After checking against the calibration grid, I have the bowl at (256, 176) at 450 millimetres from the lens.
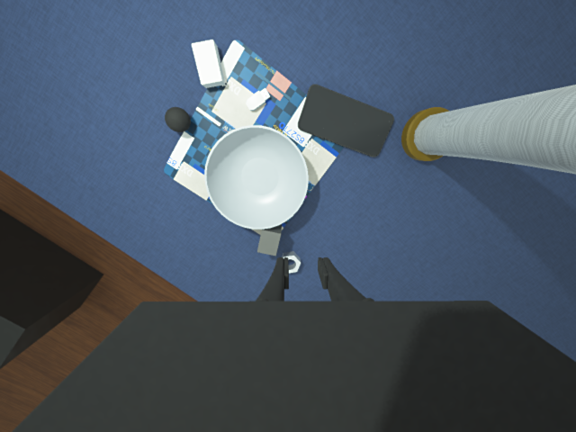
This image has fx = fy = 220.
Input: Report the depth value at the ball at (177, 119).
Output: About 384 millimetres
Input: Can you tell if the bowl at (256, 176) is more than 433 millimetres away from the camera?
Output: Yes
